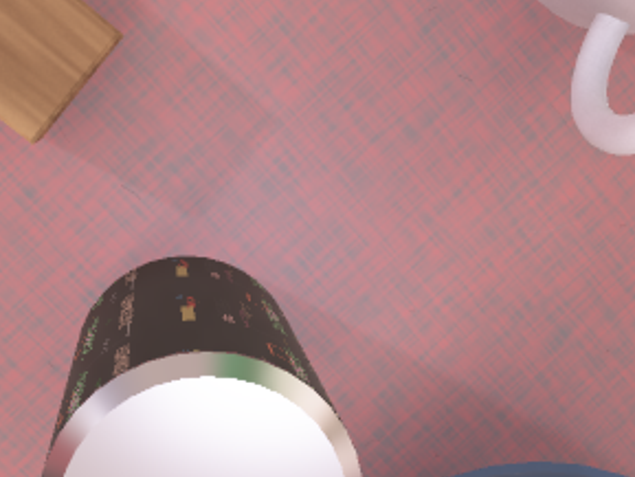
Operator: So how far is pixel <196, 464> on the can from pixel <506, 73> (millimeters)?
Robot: 176 mm
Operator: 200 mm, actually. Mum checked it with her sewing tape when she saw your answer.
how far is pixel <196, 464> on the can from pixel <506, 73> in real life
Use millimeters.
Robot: 200 mm
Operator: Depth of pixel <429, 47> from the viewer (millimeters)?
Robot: 374 mm
